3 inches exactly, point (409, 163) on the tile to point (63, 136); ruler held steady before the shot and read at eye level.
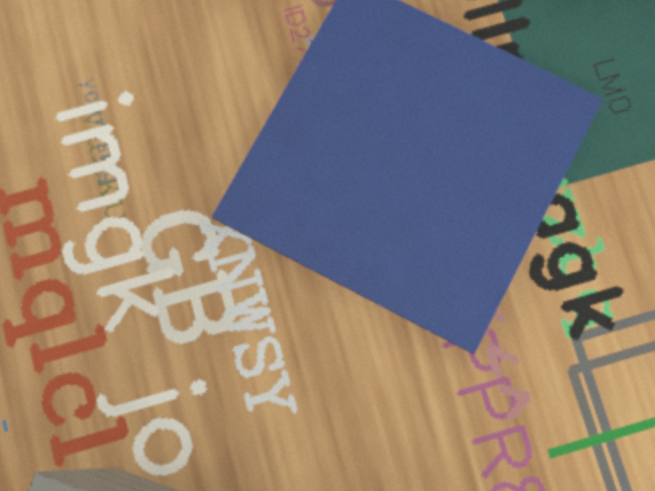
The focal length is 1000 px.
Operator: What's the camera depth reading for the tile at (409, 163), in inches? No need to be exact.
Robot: 8 inches
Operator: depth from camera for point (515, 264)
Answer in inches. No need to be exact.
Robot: 8 inches
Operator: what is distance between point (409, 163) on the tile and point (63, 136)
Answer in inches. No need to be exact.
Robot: 3 inches
